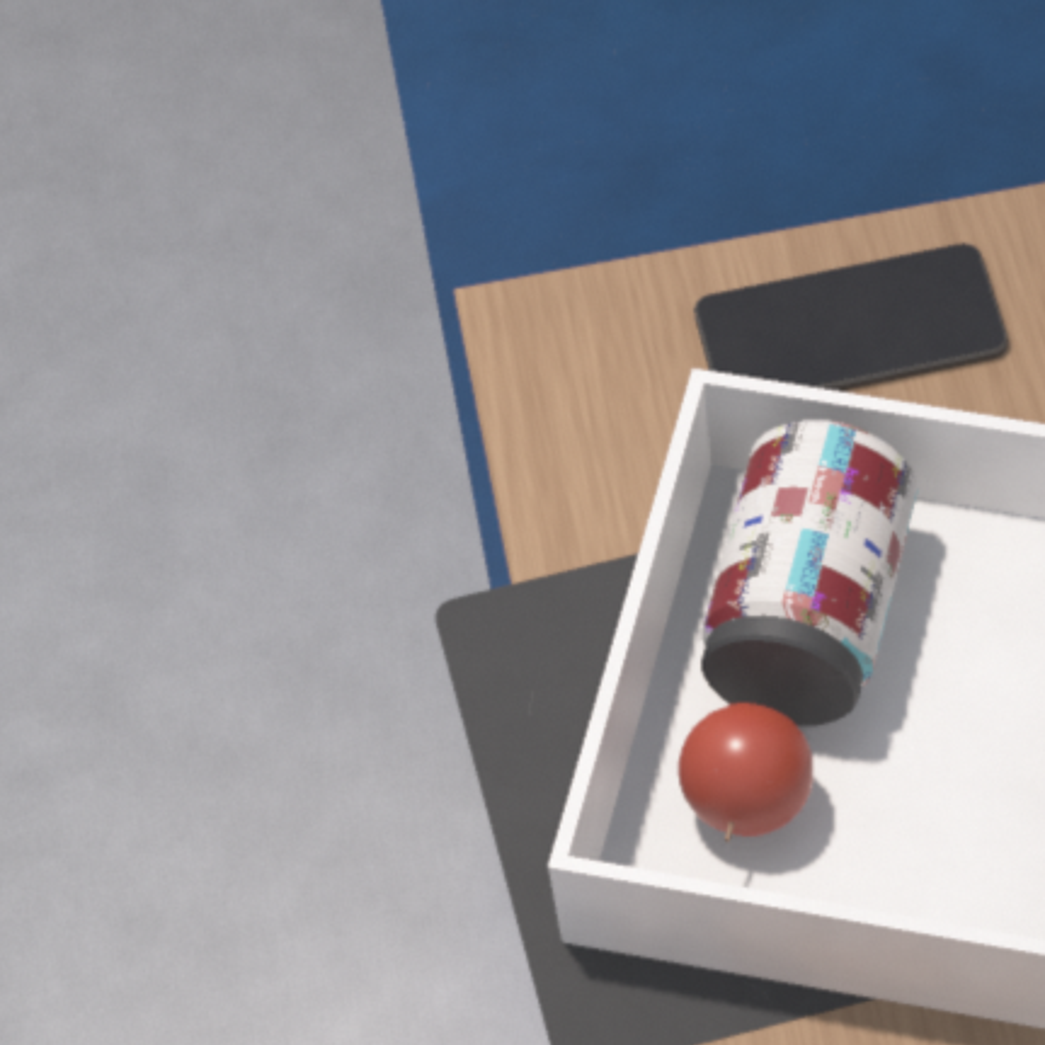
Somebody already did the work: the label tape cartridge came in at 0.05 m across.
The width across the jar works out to 0.08 m.
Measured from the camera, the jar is 1.95 m away.
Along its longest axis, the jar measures 0.15 m.
